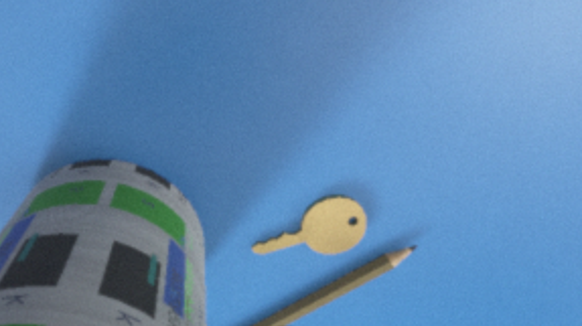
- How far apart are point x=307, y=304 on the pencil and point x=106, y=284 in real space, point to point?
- 116 millimeters
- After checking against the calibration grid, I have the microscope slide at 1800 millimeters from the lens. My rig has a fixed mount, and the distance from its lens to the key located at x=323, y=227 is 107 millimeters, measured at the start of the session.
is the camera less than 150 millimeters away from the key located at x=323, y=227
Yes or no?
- yes
